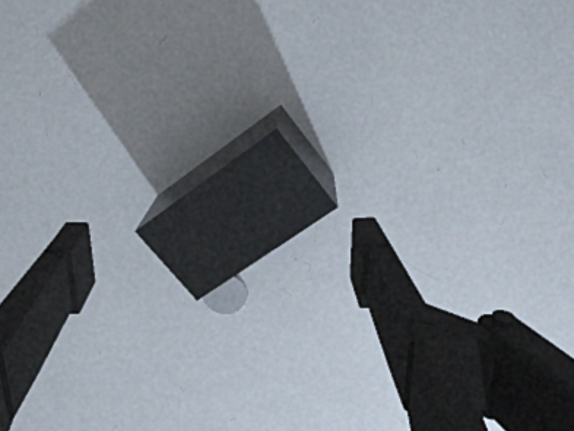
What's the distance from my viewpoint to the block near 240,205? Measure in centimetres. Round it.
22 cm

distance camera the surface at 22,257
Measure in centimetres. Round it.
28 cm

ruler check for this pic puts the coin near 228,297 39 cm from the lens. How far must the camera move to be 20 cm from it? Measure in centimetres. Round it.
19 cm

